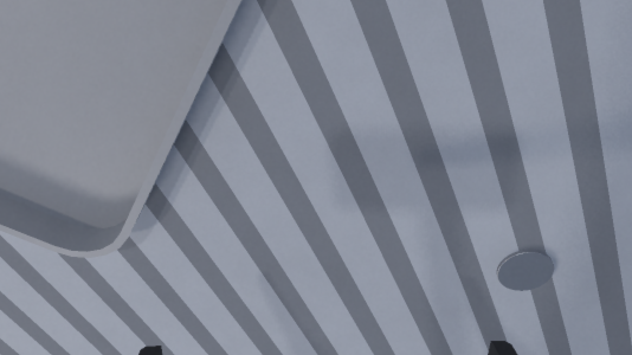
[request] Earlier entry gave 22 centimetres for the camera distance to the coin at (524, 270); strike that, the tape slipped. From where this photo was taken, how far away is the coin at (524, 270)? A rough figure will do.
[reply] About 23 centimetres
